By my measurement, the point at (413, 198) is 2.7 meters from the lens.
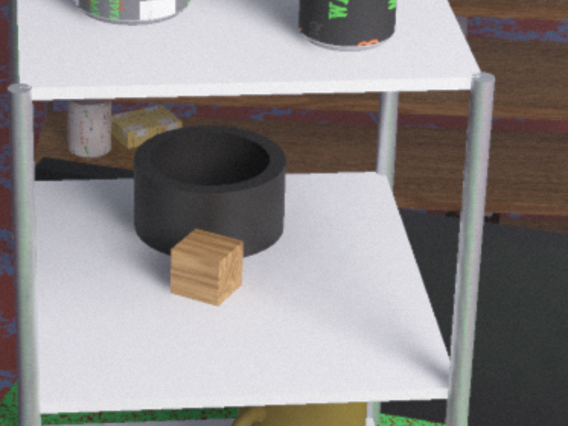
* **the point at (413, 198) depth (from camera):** 2.7 meters.
